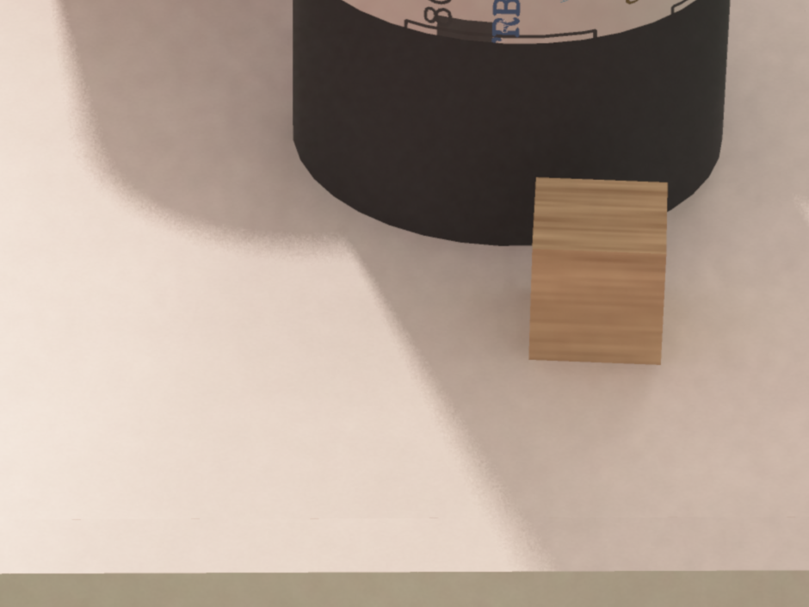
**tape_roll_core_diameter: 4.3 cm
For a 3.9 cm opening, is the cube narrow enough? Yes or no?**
yes

